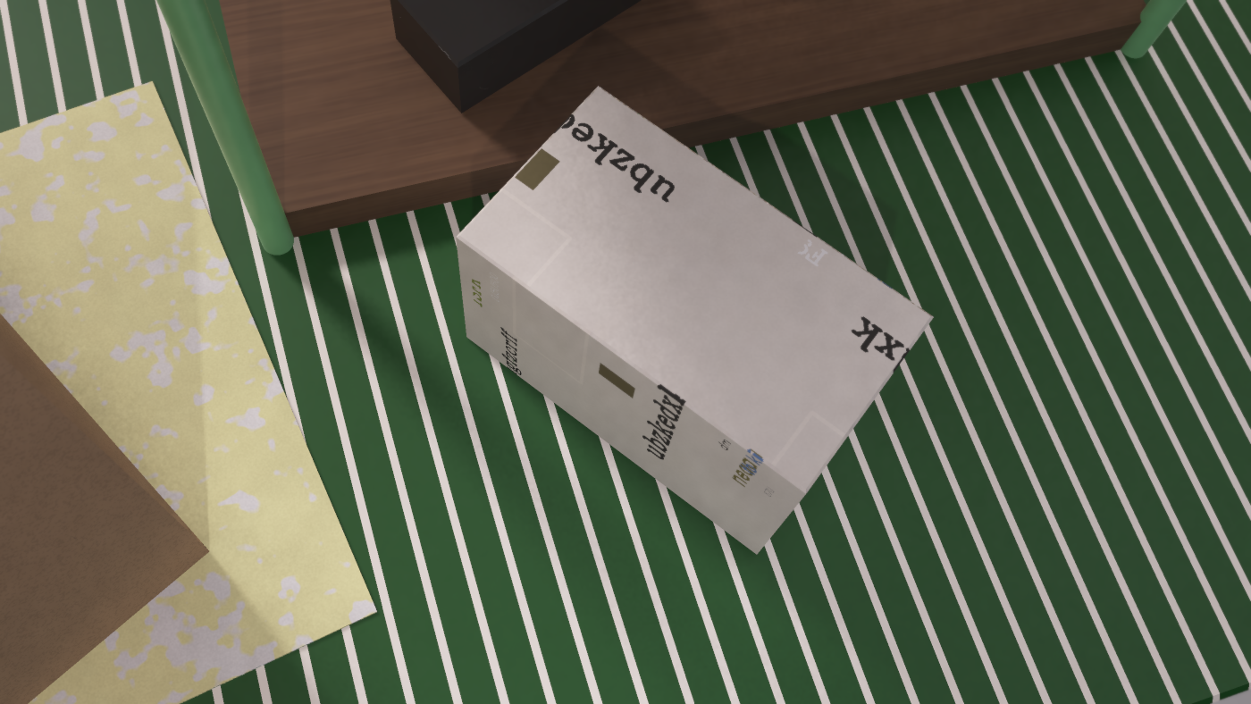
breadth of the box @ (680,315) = 12cm
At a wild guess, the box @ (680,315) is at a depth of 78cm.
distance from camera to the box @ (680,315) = 34cm
